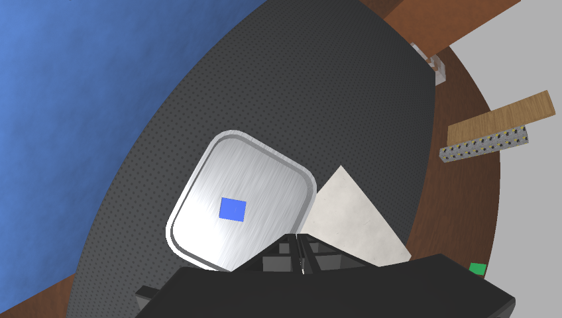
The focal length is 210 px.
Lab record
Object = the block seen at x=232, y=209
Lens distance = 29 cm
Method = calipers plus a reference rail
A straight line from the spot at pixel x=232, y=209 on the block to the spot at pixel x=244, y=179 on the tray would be 7 cm long.
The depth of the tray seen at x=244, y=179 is 34 cm.
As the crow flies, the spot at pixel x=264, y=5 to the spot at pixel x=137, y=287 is 67 cm.
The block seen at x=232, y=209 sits 29 cm from the camera.
